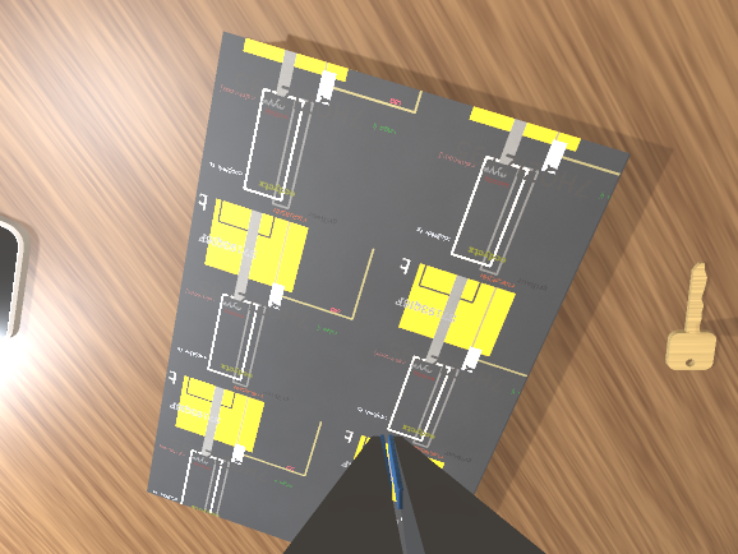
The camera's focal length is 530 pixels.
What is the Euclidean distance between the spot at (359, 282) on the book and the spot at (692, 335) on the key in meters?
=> roughly 0.153 meters
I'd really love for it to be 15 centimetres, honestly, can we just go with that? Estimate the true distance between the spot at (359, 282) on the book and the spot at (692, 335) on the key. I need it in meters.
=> I get 0.153 meters.
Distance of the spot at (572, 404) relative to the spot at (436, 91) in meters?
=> The distance is about 0.164 meters.
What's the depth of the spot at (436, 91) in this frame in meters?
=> Roughly 0.226 meters from the viewpoint.
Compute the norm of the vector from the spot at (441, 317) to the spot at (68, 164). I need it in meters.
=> Estimated: 0.198 meters.
